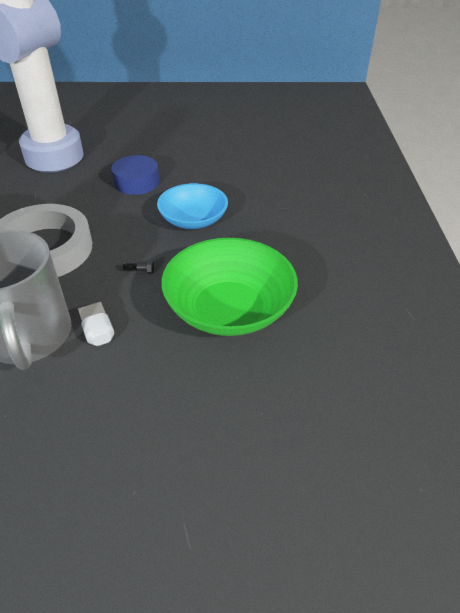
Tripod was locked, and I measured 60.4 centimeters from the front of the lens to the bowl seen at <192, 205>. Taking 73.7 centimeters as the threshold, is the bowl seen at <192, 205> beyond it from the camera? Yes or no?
no
